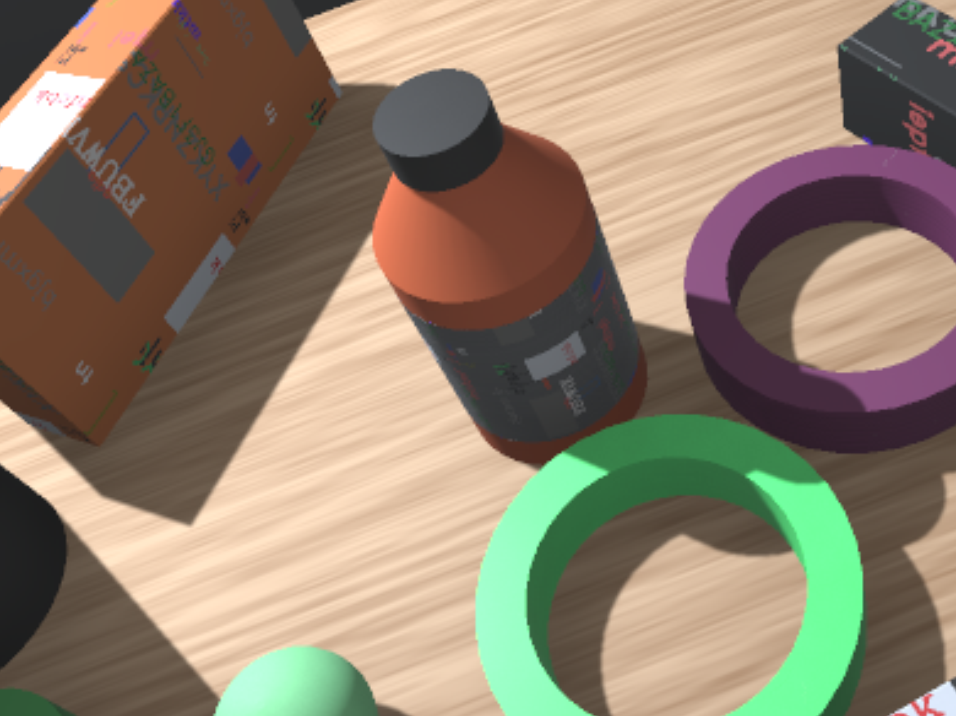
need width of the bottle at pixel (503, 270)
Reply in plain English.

The physical width of the bottle at pixel (503, 270) comes out to 5.7 centimetres.

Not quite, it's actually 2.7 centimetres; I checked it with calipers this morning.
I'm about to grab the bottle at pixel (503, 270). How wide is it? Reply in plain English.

Measured across, the bottle at pixel (503, 270) comes to 2.7 centimetres.

